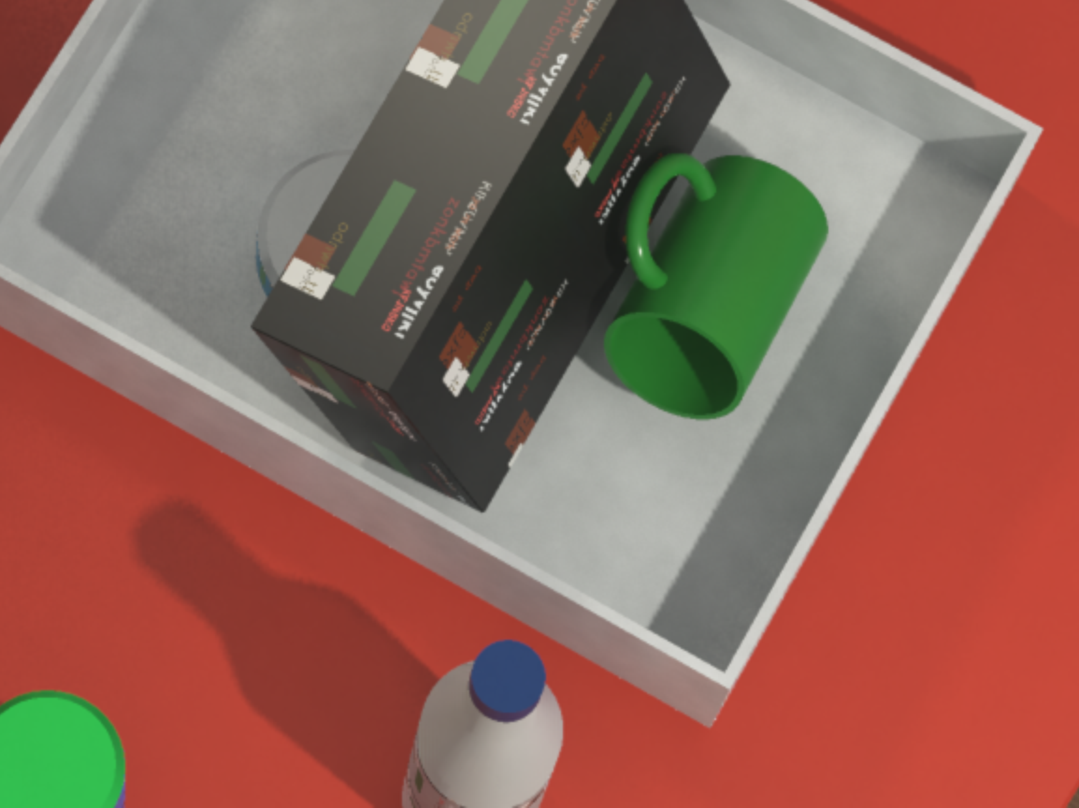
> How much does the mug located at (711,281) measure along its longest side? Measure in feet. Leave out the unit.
0.4
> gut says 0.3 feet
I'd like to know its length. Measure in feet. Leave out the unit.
0.4
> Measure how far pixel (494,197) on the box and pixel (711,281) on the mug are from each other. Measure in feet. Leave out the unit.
0.5
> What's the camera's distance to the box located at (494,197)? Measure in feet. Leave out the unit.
7.2
